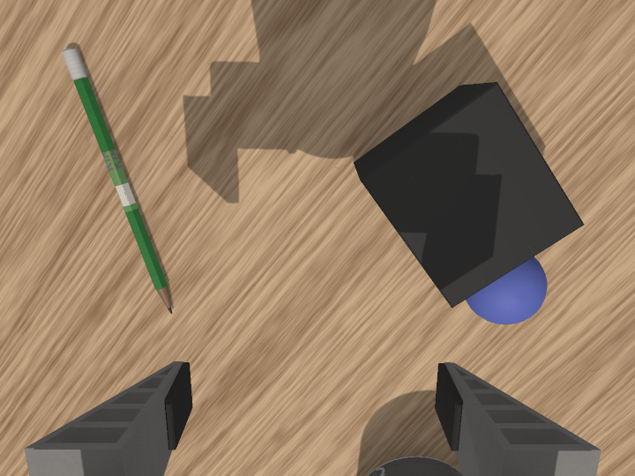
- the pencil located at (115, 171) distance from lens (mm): 246
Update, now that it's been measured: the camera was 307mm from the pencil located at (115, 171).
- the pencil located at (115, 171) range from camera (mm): 307
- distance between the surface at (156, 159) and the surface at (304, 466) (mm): 252
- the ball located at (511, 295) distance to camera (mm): 281
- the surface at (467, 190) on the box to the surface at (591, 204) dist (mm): 124
